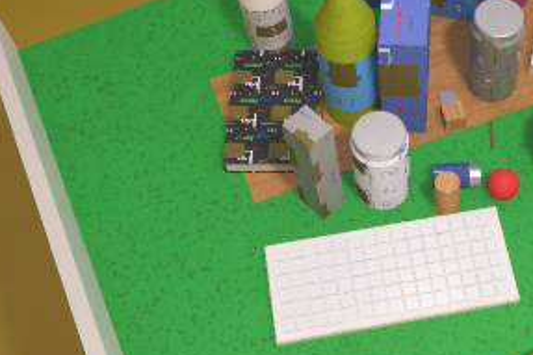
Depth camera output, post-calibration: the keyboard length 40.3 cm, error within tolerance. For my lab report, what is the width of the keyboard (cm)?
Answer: About 16.9 cm.
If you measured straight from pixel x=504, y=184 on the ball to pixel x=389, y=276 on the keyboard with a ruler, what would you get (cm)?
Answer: About 25.4 cm.
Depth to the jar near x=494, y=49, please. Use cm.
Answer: About 165.2 cm.
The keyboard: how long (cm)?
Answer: 40.3 cm.
